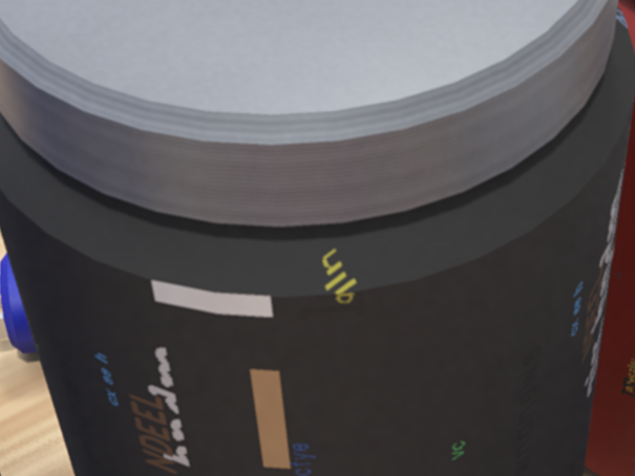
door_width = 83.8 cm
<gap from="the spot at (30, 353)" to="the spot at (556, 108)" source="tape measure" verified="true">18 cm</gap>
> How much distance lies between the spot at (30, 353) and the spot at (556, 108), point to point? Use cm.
18
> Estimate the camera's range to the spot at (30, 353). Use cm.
29.8
